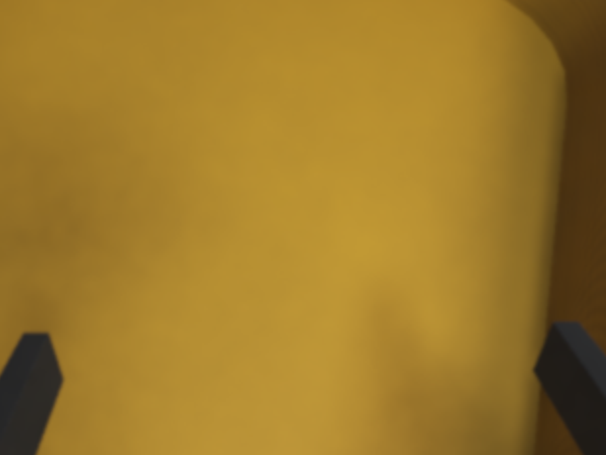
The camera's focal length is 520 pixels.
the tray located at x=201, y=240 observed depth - 19.9 cm
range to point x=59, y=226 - 19.2 cm
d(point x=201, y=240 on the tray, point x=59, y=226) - 5.5 cm
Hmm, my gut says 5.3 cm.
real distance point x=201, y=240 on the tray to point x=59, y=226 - 5.5 cm
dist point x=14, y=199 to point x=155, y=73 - 7.9 cm
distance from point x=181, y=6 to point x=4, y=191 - 11.5 cm
